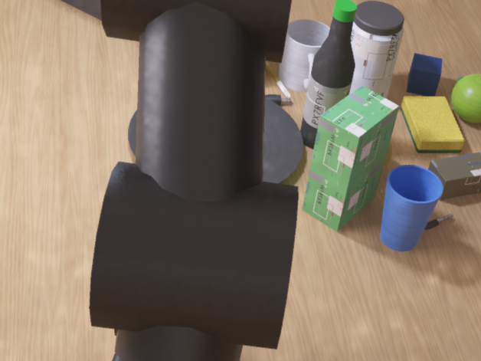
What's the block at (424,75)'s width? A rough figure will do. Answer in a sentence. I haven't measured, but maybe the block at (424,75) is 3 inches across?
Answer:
The block at (424,75) measures 2 inches across.
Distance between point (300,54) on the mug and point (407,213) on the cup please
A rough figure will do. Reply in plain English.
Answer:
Straight-line distance, point (300,54) on the mug to point (407,213) on the cup: 14 inches.
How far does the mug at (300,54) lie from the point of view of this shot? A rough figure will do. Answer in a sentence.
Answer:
The mug at (300,54) sits 56 inches from the camera.
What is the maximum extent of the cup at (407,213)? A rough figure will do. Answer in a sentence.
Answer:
The overall length of the cup at (407,213) works out to 5 inches.
